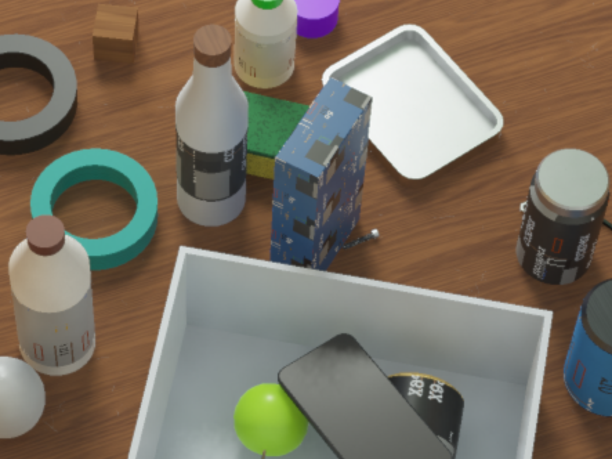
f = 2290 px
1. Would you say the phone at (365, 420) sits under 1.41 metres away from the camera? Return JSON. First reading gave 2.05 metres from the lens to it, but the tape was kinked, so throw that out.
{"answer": false}
